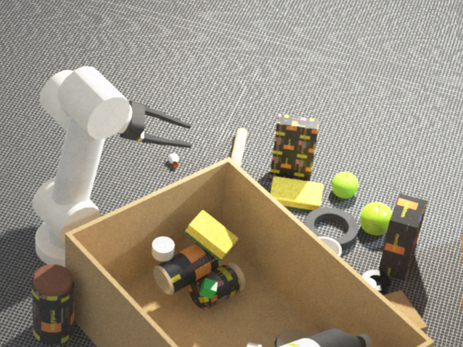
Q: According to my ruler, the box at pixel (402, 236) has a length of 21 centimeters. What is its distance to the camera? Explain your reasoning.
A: Physical span = 21.0 cm (given)
Opposite edges: (392, 277), (412, 196)
Apparent span = sqrt((412 - 392)**2 + (277 - 196)**2) = 83 px
Focal length ~ 1390 px
Distance from the camera = focal length * physical span / apparent span = 1390 * 21.0 / 83 = 351.7 cm
